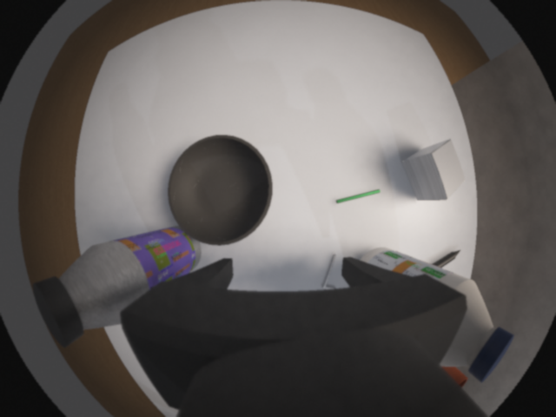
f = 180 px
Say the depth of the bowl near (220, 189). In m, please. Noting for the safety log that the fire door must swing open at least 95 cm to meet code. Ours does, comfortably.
0.163 meters
